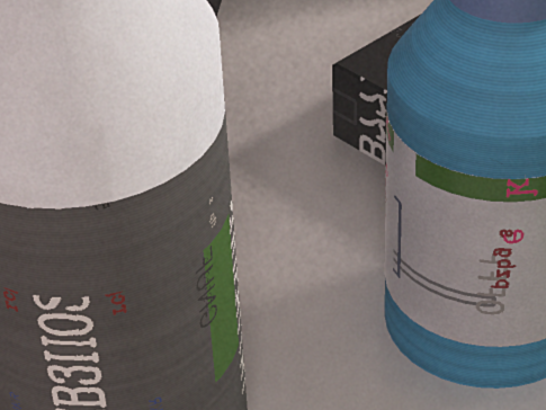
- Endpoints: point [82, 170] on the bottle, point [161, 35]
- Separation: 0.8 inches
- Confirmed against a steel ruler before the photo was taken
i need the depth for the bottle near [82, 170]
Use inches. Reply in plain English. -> The camera is 7.5 inches from the bottle near [82, 170].
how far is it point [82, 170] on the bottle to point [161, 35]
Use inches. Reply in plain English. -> The answer is 0.8 inches.
